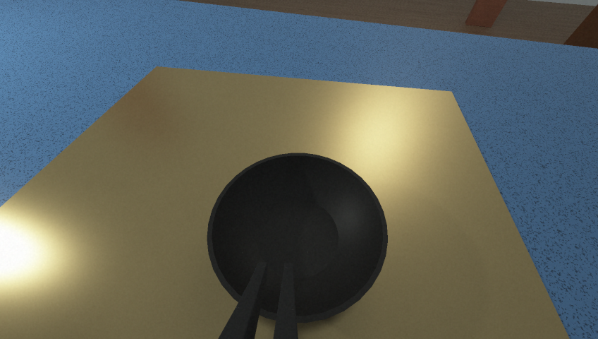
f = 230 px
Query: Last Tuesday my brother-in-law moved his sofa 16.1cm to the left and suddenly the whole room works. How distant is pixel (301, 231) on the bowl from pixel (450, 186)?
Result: 14.4cm.
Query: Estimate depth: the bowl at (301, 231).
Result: 17.4cm.
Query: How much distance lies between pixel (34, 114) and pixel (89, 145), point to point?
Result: 11cm.
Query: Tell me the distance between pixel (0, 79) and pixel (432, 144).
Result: 57.7cm.
